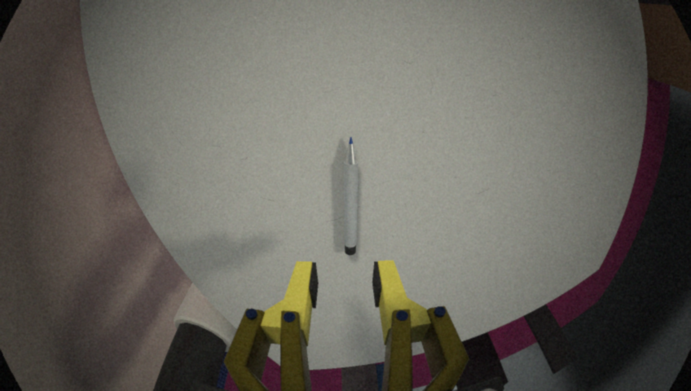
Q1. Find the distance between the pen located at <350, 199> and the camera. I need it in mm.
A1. About 150 mm from the camera.

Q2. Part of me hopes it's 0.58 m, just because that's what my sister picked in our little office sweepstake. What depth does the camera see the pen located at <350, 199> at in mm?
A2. It's about 150 mm away.

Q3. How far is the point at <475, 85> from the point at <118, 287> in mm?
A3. The distance is about 629 mm.

